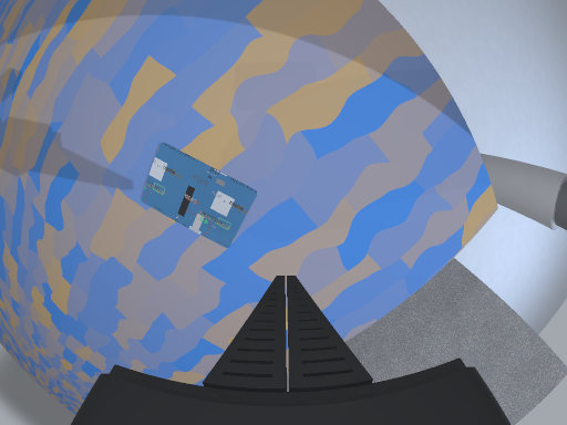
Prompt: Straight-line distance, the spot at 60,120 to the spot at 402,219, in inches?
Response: 13.4 in

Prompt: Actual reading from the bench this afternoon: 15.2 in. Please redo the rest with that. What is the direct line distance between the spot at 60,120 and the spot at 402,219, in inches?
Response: 15.2 in

